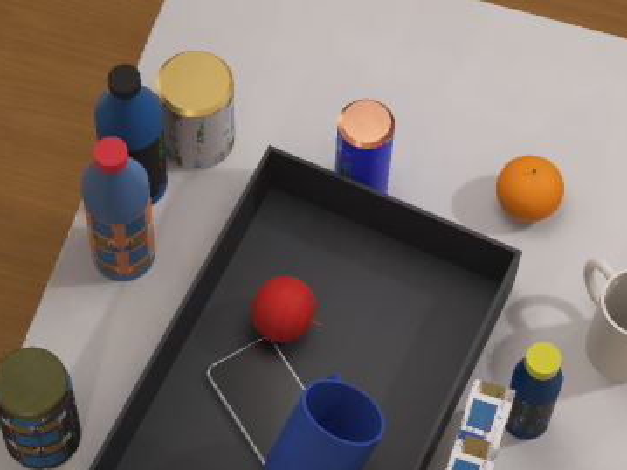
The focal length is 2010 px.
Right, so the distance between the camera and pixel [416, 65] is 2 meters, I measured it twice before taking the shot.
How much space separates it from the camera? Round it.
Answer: 2 meters
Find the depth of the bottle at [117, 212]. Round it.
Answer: 1.8 meters
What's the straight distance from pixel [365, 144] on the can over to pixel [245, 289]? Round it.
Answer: 0.2 meters
